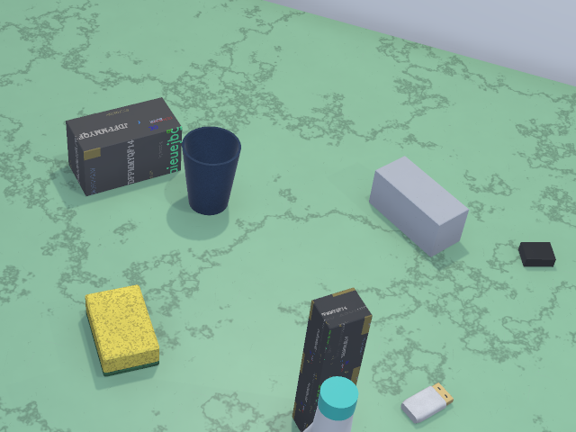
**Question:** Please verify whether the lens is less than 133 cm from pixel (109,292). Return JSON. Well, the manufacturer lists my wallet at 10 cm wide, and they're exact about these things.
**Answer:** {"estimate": true}

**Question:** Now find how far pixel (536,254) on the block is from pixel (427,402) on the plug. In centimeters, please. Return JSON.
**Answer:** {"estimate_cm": 27}

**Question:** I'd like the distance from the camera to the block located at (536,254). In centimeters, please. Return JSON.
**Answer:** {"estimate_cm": 126}

